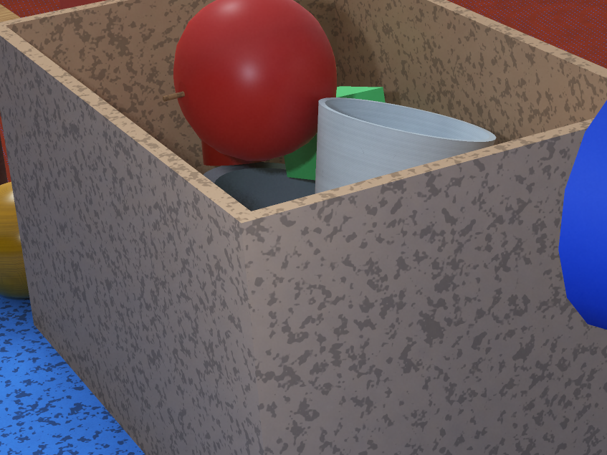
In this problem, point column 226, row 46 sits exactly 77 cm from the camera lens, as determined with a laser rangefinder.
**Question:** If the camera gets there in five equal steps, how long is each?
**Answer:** 15.4 cm

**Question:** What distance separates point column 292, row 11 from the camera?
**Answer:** around 78.4 cm

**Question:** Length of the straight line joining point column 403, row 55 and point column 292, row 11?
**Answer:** around 10.9 cm

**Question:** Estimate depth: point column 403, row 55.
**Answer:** around 87.6 cm

